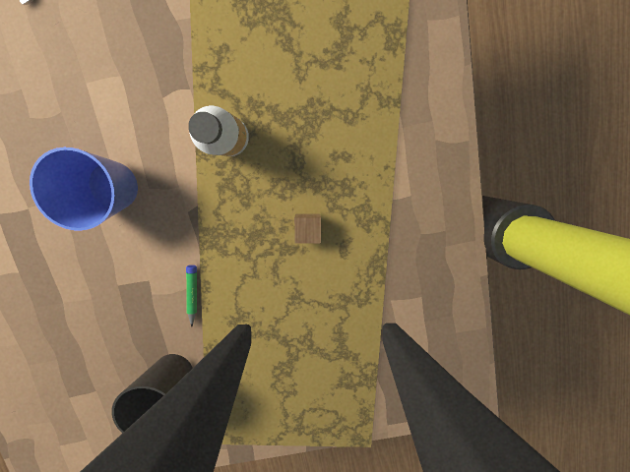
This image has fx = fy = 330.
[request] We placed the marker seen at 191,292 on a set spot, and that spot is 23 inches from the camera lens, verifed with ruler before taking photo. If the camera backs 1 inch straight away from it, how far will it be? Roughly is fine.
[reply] 24 inches
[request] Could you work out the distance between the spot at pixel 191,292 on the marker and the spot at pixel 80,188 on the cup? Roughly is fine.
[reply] 10 inches
